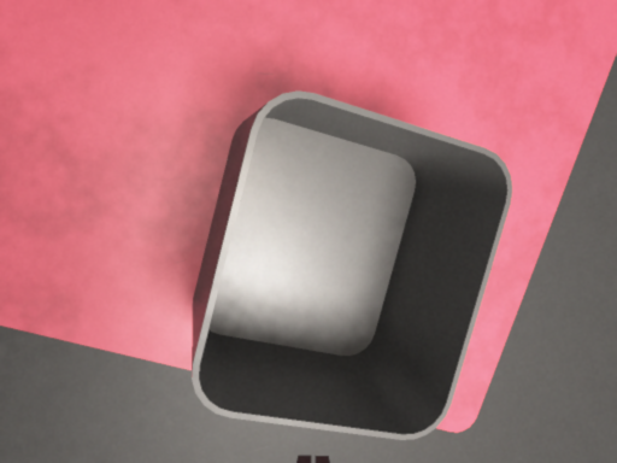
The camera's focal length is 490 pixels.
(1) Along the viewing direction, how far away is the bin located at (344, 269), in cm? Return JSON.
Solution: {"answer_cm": 26.7}
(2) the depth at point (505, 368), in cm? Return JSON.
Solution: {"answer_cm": 30.6}
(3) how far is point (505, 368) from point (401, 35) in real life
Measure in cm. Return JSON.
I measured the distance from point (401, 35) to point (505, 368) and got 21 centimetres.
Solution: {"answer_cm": 21}
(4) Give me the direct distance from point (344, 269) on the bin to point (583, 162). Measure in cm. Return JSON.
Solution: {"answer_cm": 16.5}
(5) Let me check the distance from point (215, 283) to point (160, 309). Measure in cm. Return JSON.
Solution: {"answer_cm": 9.4}
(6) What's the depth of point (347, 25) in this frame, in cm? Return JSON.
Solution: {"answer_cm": 25.2}
